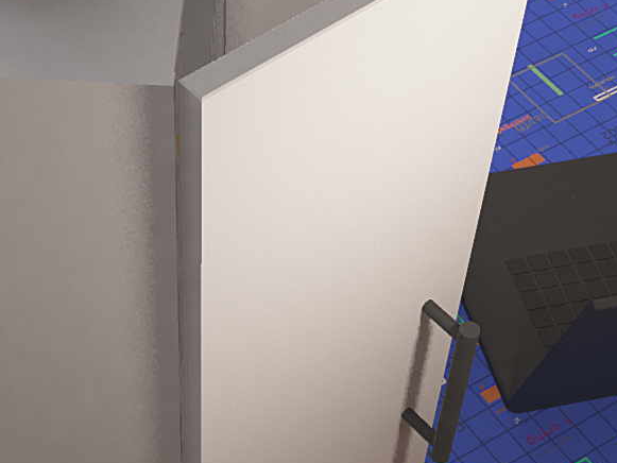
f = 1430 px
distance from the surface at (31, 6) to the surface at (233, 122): 90 mm
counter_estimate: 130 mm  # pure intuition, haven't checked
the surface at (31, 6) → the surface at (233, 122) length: 90 mm
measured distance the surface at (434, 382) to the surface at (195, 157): 356 mm
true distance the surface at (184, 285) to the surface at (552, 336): 635 mm
